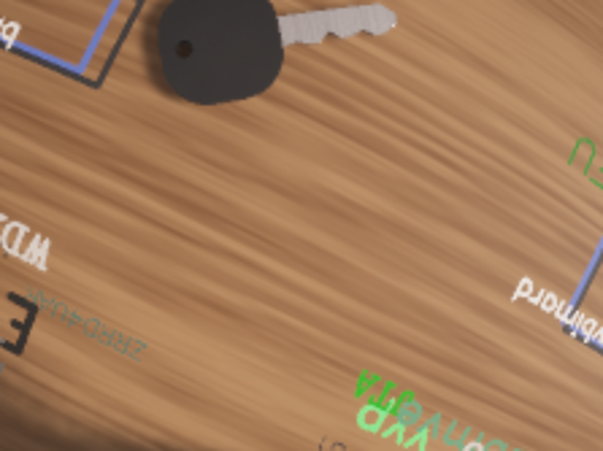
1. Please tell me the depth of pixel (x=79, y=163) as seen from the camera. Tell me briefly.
It's about 12.3 centimeters away.
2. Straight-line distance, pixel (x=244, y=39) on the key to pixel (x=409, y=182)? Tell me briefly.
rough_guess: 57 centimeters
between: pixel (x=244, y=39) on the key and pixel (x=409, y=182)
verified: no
Somewhere around 4.8 centimeters.
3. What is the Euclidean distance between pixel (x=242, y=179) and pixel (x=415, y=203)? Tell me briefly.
Straight line: 3.9 centimeters.
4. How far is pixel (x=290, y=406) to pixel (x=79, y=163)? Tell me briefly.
Straight line: 7.5 centimeters.
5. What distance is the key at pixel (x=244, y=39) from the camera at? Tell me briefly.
It's 12.1 centimeters away.
